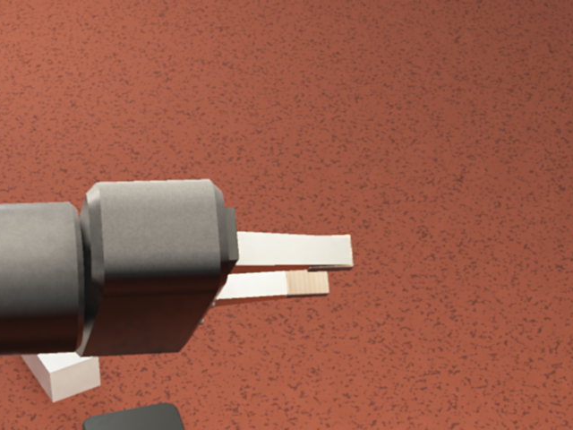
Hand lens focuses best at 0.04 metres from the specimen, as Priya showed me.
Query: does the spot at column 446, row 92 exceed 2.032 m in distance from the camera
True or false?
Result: false
